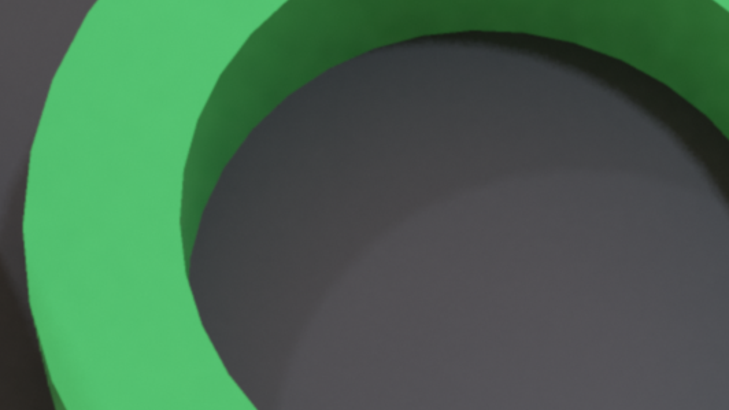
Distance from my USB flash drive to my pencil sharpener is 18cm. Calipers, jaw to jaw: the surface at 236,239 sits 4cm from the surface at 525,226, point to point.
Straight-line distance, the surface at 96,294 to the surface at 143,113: 2.6cm.
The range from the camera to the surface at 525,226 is 33.3cm.
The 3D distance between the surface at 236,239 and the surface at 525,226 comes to 4cm.
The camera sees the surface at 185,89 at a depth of 31.1cm.
